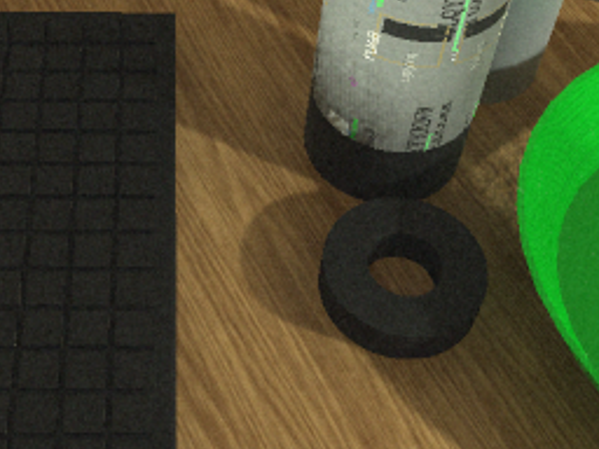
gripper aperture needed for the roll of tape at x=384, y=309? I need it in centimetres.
6.8

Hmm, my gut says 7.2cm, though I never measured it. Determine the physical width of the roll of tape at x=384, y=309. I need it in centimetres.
6.8

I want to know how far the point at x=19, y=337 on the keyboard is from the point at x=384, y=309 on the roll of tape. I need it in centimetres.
15.2

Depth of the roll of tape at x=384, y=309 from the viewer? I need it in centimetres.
49

